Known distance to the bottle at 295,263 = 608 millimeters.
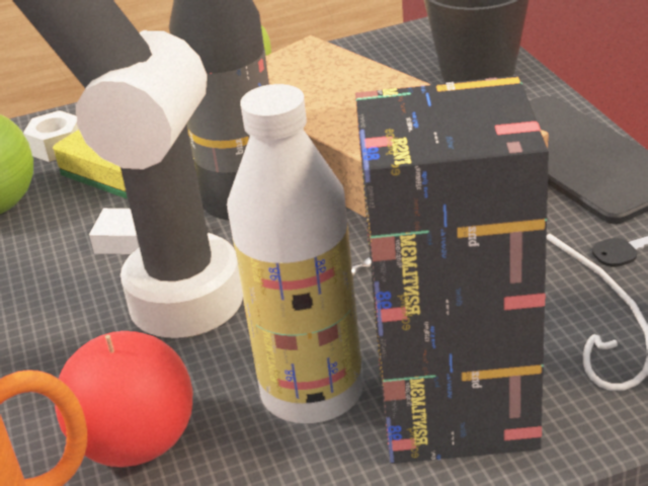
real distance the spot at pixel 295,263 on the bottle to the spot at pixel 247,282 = 38 millimeters.
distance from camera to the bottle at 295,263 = 608 millimeters.
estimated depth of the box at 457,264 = 562 millimeters.
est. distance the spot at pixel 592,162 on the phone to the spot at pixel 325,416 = 328 millimeters.
